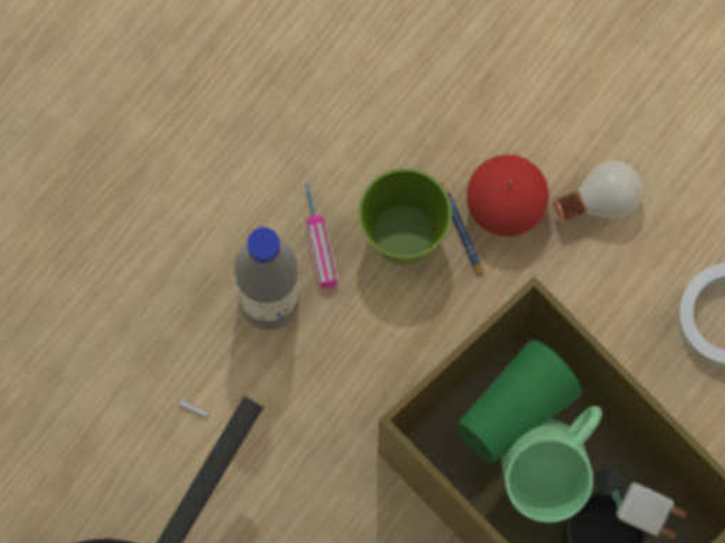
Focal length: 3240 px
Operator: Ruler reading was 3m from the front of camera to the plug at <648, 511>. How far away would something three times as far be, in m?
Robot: 9
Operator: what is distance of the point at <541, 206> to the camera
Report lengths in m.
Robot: 3.14
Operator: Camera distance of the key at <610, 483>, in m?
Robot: 3.03
